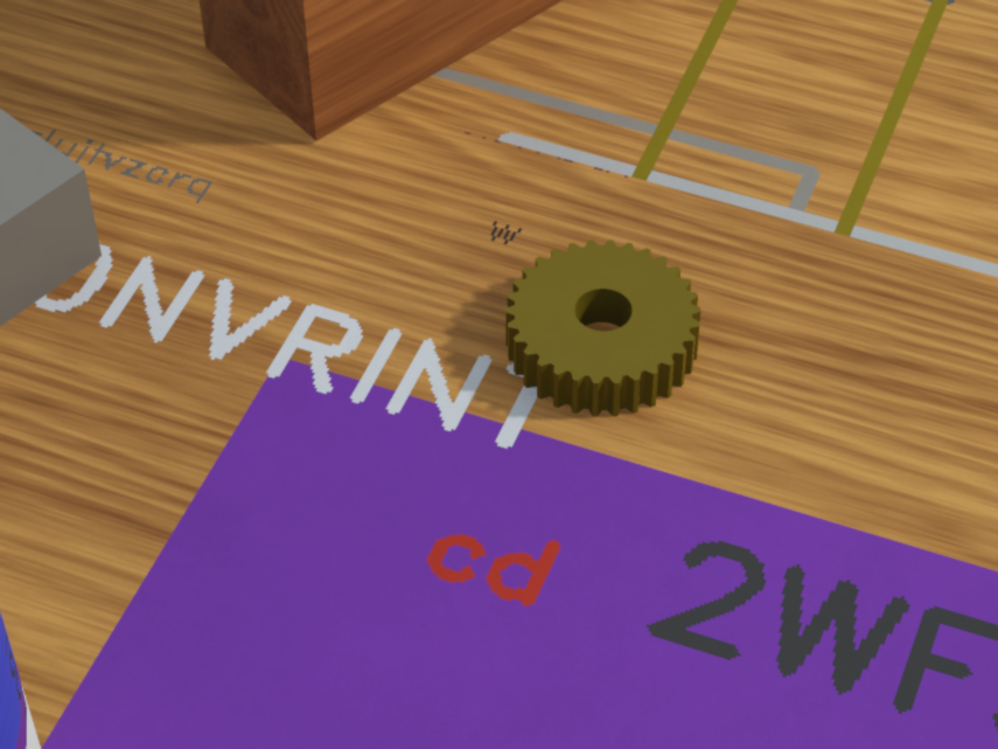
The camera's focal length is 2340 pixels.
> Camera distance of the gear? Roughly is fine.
44 cm
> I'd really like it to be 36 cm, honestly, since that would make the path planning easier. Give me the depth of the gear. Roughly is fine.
44 cm
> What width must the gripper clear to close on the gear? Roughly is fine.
4 cm
